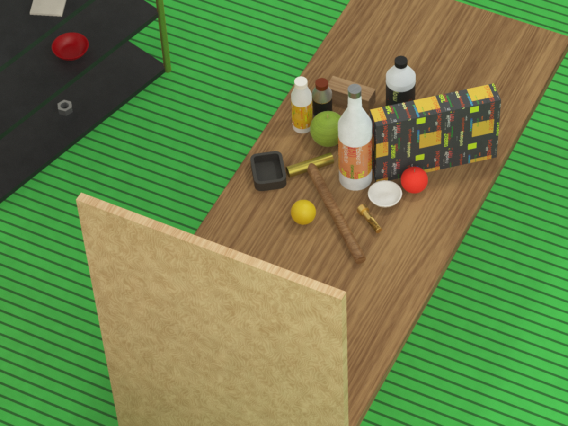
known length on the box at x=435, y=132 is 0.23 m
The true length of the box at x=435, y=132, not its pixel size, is 0.23 m.
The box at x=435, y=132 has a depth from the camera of 3.32 m.
